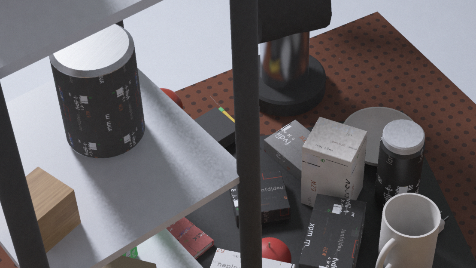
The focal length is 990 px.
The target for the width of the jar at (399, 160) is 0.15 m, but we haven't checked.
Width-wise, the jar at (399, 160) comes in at 0.06 m.
